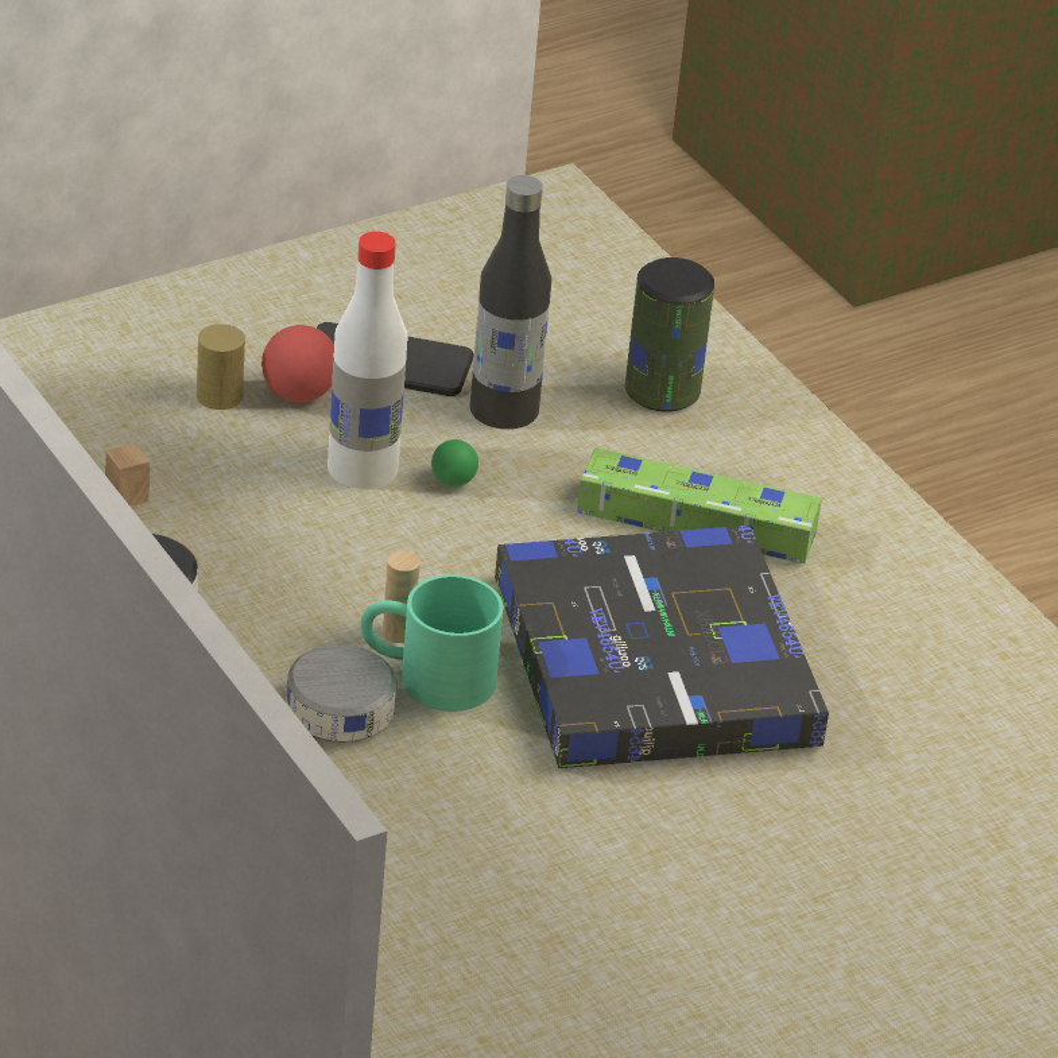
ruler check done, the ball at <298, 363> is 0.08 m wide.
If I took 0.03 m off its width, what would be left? 0.05 m
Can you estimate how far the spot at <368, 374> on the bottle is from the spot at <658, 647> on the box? about 0.45 m
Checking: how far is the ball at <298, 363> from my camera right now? about 4.52 m
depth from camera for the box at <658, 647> about 4.18 m
